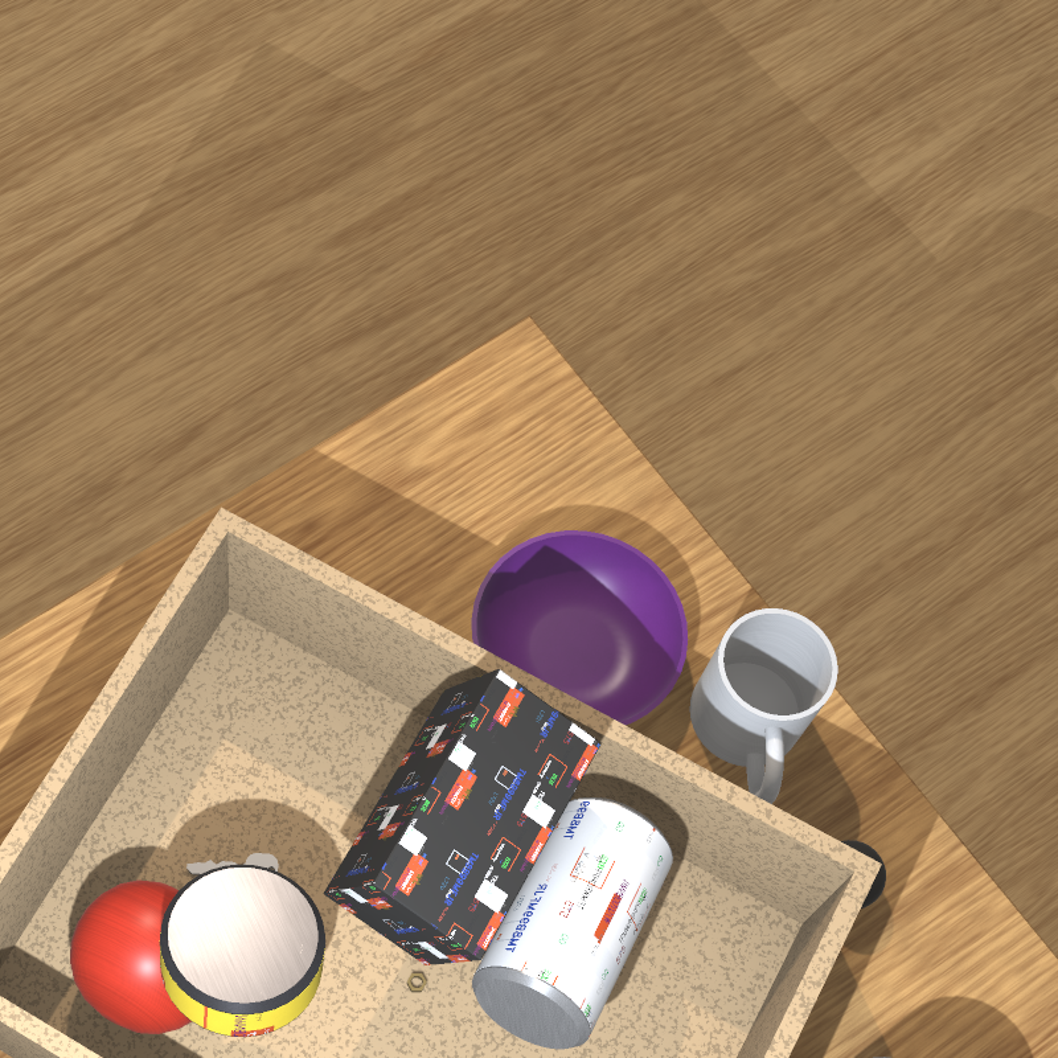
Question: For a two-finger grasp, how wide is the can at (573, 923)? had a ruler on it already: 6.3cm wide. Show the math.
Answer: Real size ≈ 6.3 cm (your figure)
Answer: 6.3 cm
